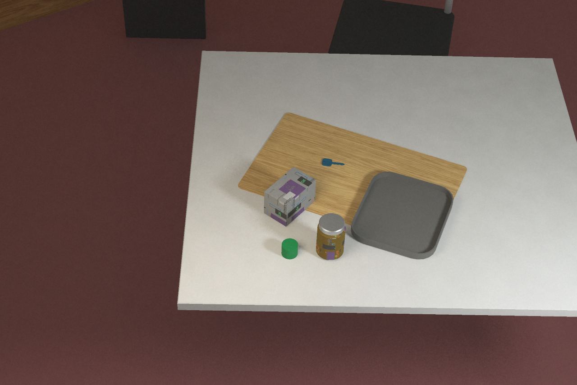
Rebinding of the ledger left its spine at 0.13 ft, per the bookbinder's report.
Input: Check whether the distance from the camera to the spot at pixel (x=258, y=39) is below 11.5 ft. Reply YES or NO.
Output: NO.
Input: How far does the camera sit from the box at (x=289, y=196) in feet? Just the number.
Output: 8.3
